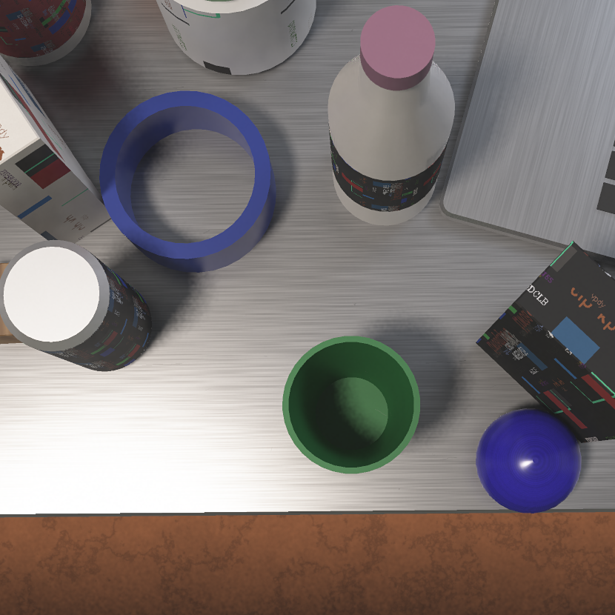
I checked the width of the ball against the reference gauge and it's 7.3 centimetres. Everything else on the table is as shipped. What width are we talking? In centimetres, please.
7.3 centimetres
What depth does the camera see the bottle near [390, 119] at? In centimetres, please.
74.4 centimetres
